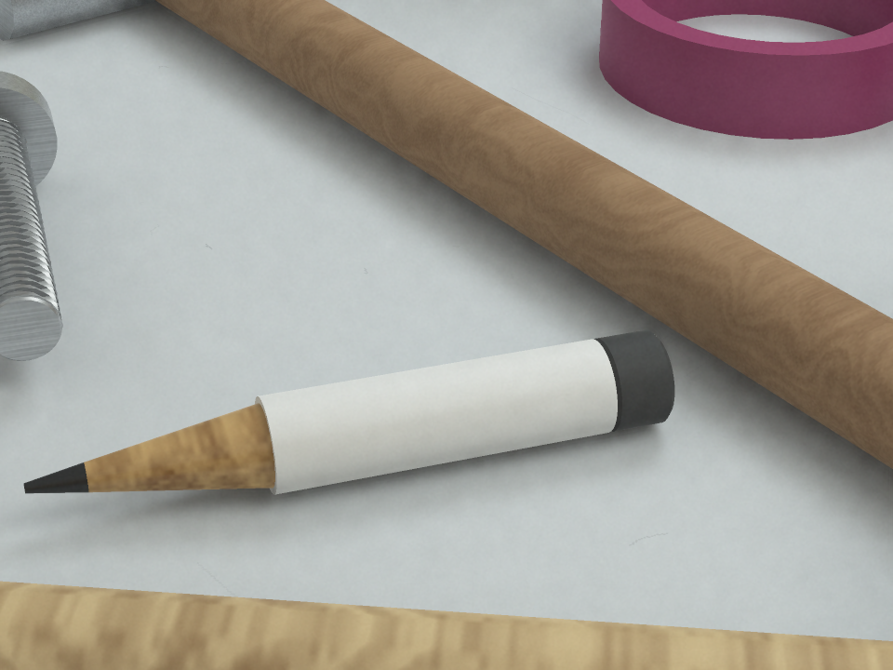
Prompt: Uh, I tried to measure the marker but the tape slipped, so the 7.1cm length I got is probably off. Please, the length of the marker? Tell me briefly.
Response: 12.5cm.

